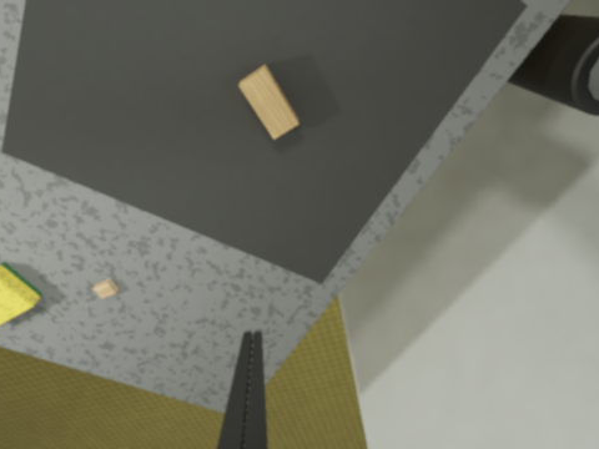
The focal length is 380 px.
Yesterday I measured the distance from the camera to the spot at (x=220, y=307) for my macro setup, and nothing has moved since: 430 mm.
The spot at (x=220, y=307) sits 430 mm from the camera.
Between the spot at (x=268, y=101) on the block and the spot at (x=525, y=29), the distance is 202 mm.
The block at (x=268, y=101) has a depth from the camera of 299 mm.
